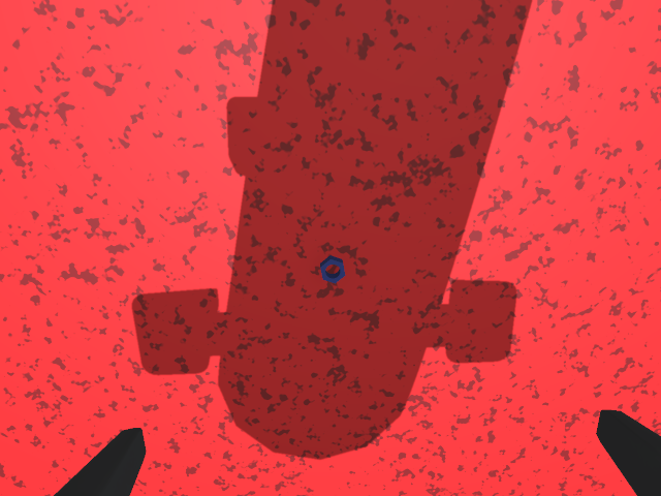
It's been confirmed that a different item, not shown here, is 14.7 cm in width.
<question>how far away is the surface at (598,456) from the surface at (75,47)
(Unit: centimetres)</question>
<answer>~29.7 cm</answer>
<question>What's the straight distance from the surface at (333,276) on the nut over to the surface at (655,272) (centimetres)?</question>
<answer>~14.2 cm</answer>
